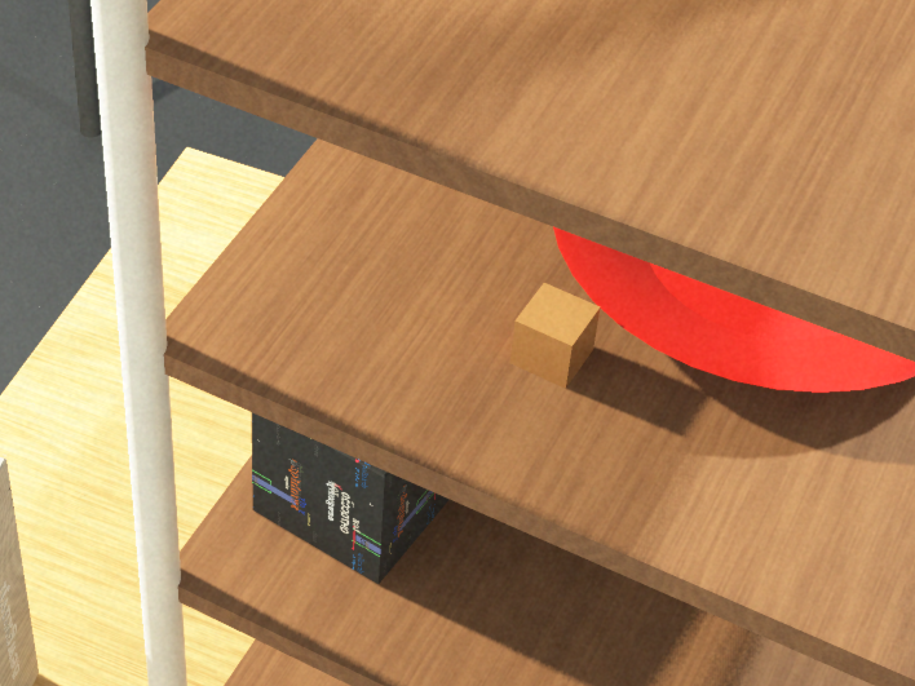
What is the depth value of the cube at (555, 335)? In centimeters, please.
The camera is 69.4 centimetres from the cube at (555, 335).

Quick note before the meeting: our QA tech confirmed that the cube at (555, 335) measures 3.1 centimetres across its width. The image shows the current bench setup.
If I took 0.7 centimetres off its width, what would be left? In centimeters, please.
That would be 2.4 centimetres.

